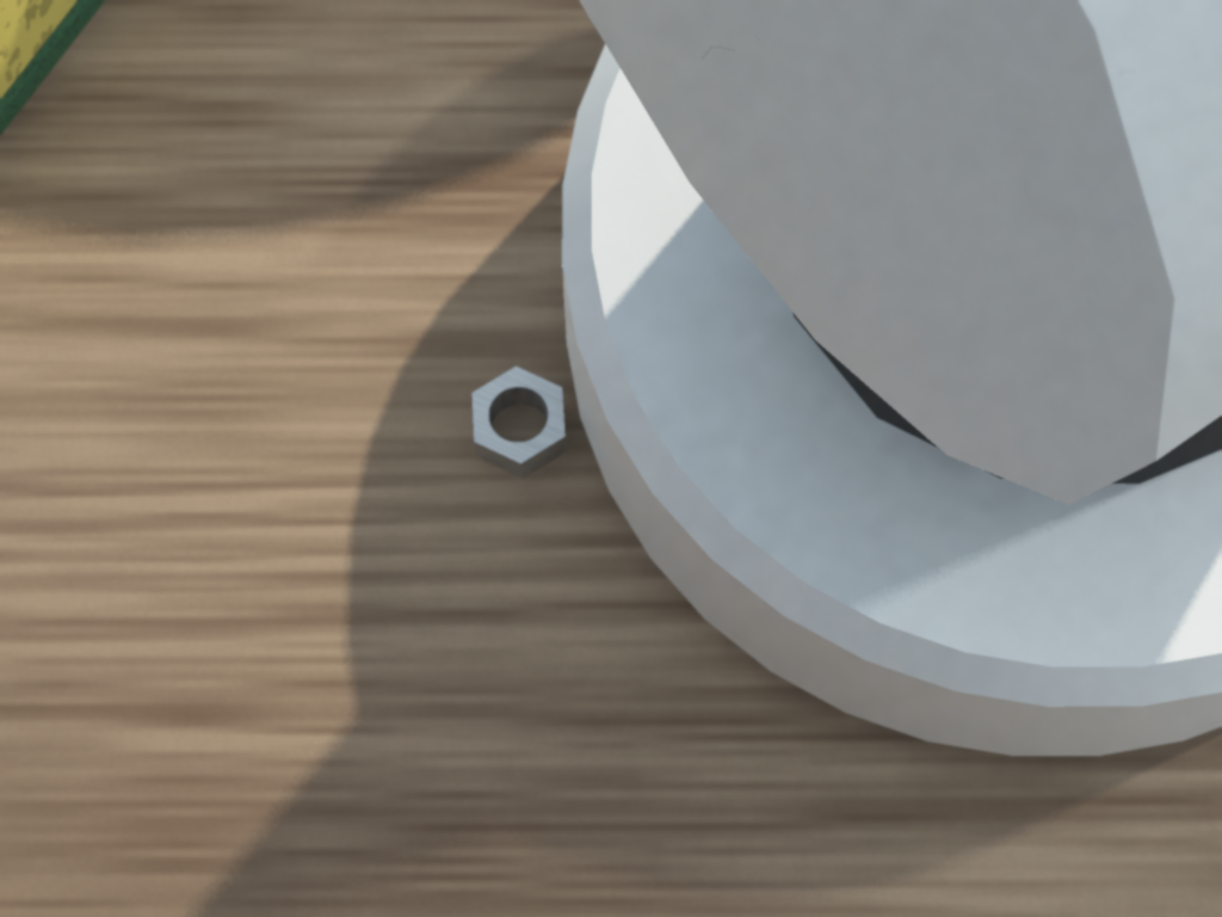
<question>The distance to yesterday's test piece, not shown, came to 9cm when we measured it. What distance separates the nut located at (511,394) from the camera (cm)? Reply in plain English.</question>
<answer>It's about 34cm away.</answer>
